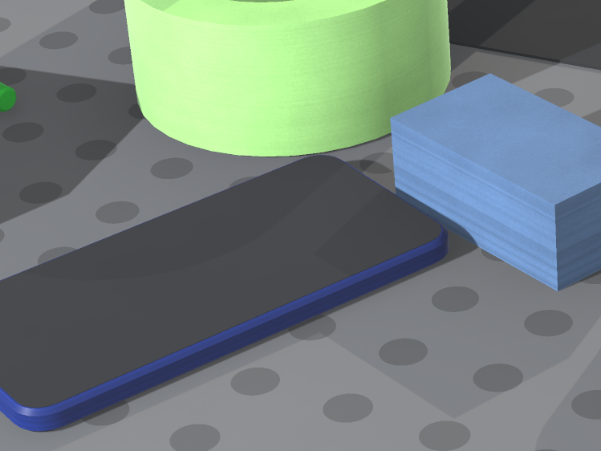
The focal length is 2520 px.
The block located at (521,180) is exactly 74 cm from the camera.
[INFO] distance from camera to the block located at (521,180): 74 cm.
